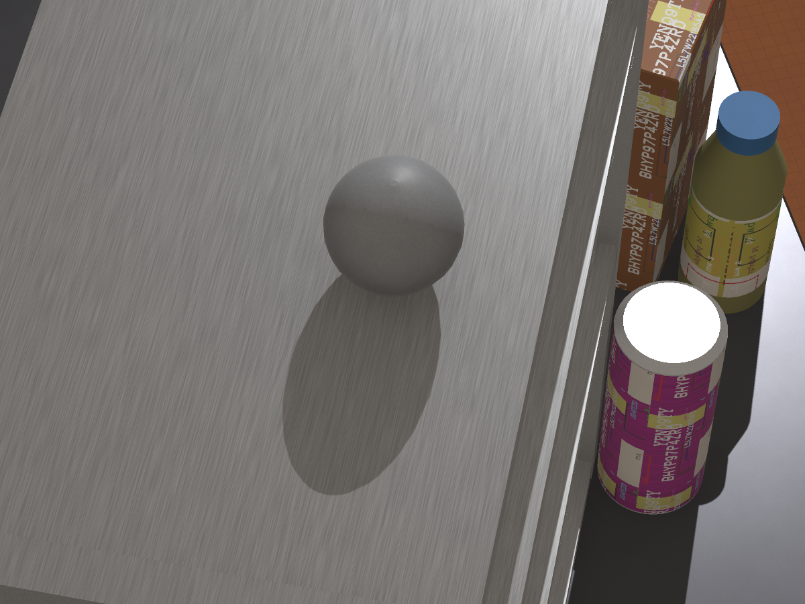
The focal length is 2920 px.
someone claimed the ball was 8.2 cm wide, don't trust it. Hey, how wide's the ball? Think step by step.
Depth ~ 81.6 cm
Edge pixels: (323, 225), (463, 225)
Size in the image = 463 - 323 = 140 px
Actual size = depth * size in the image / focal length = 81.6 * 140 / 2920 = 3.9 cm
